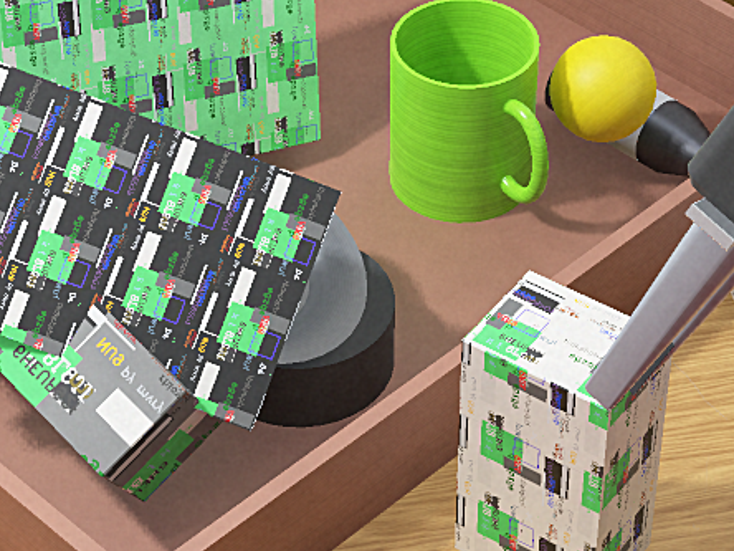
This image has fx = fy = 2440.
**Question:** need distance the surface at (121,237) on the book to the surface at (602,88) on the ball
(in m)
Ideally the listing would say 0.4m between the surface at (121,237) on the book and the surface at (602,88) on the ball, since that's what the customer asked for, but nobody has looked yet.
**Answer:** 0.3

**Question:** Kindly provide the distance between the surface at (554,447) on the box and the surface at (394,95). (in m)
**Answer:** 0.3

